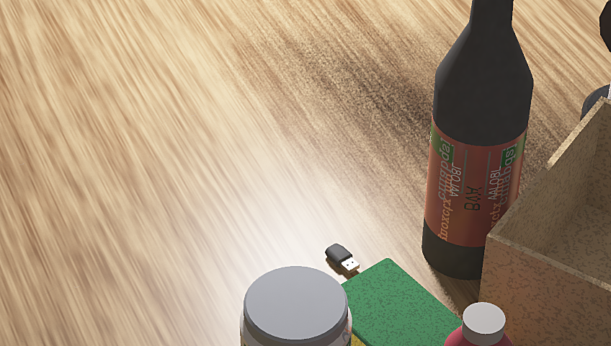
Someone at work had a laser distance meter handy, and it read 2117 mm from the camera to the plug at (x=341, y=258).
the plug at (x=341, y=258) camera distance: 2117 mm
